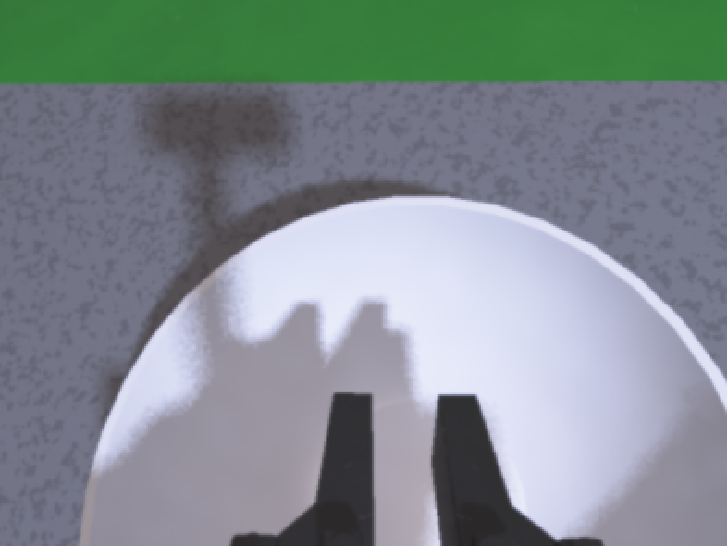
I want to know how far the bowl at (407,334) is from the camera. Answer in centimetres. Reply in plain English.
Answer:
Maybe 21.9 centimeters.
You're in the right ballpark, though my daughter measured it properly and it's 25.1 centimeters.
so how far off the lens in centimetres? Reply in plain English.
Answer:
25.1 centimeters, as you mentioned.
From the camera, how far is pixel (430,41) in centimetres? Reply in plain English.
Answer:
That's 33.1 centimeters.
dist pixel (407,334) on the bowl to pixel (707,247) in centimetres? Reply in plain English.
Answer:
I get 13.3 centimeters.
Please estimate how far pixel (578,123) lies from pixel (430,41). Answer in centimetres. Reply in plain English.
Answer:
I get 9.5 centimeters.
